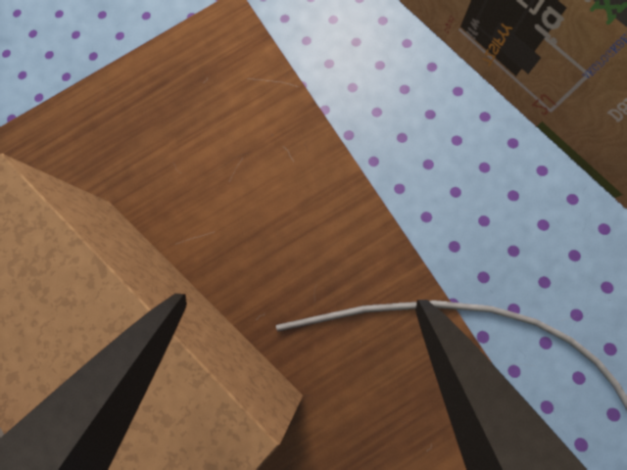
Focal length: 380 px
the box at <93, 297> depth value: 0.173 meters
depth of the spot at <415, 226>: 0.26 meters
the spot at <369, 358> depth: 0.246 meters
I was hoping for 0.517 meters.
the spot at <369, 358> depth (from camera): 0.246 meters
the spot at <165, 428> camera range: 0.16 meters
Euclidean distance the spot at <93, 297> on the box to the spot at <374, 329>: 0.163 meters
